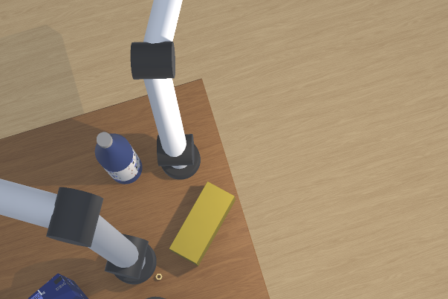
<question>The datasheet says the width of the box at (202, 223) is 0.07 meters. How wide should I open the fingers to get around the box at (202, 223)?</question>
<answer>0.07 meters.</answer>
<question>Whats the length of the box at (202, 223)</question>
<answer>0.16 meters.</answer>
